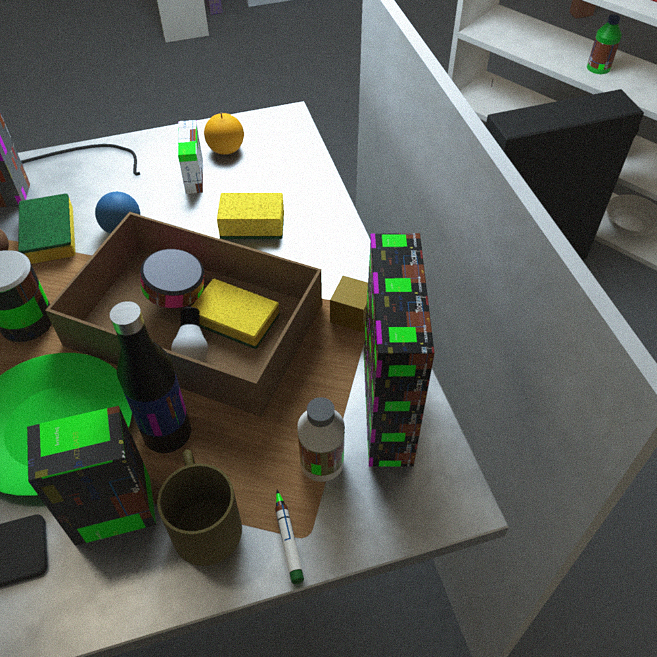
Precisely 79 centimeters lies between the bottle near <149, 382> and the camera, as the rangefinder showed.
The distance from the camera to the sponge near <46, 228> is 111.5 centimeters.
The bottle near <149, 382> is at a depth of 79 centimeters.
